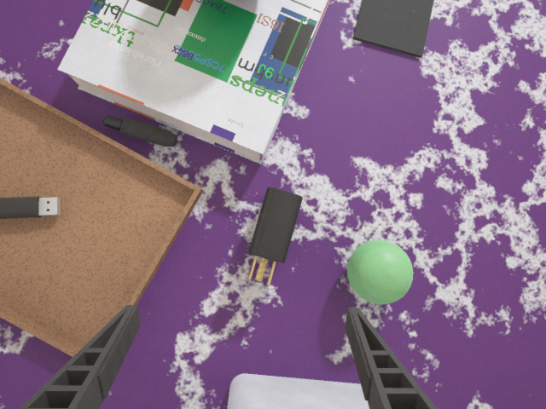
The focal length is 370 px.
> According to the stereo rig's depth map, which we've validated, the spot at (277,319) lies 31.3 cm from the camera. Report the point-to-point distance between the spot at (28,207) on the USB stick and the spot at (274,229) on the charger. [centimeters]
19.8
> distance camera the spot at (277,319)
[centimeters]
31.3
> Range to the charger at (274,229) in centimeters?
27.6
